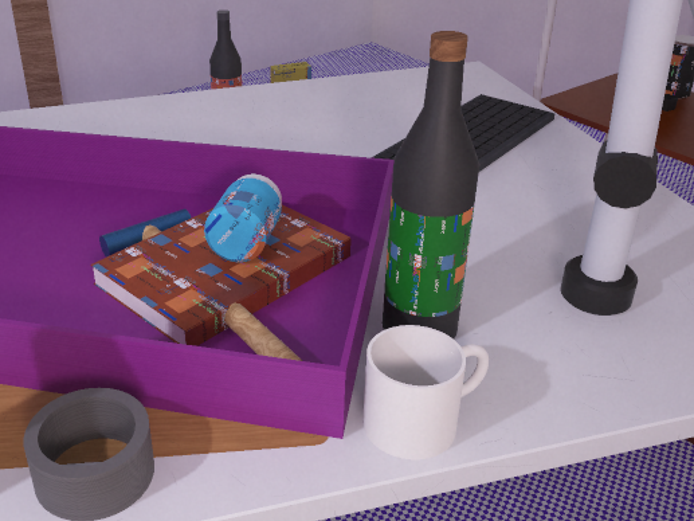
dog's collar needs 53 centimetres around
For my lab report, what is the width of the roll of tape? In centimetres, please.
Around 9.1 cm.
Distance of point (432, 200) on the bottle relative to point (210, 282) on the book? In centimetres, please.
Around 26.1 cm.
